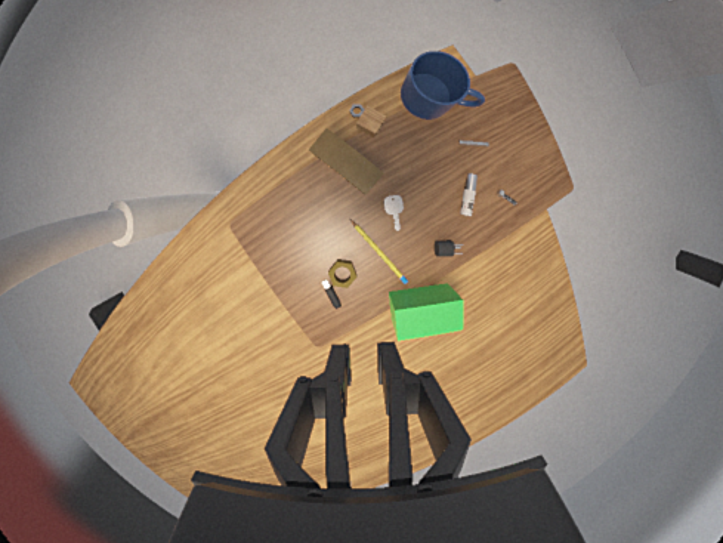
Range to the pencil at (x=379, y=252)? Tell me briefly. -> Somewhere near 423 millimeters.
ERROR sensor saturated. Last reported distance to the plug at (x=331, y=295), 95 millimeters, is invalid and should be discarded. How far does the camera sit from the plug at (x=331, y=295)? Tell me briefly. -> Estimated at 435 millimeters.
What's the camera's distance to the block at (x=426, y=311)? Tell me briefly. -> 379 millimeters or so.
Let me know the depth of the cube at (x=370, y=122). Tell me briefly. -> 346 millimeters or so.
